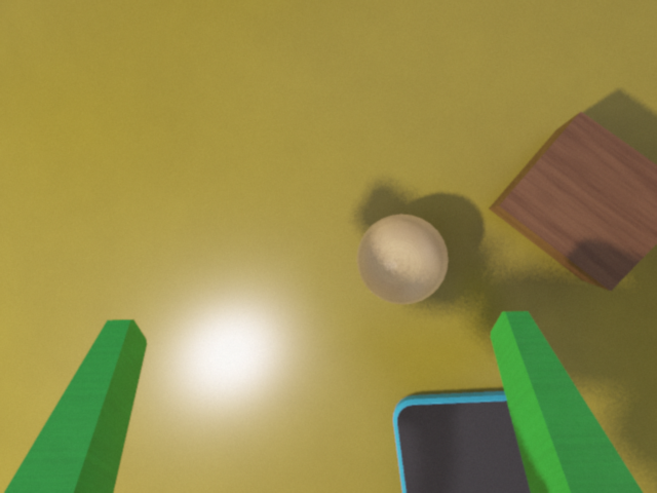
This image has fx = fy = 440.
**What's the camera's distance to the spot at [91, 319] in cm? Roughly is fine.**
26 centimeters

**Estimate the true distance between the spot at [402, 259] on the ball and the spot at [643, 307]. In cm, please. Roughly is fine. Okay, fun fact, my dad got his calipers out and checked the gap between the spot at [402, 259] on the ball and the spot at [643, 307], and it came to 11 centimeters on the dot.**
11 centimeters

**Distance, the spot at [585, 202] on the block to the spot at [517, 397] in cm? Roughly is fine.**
8 centimeters

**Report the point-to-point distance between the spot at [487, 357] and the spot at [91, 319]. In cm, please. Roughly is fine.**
22 centimeters

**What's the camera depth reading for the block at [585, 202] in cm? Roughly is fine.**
17 centimeters

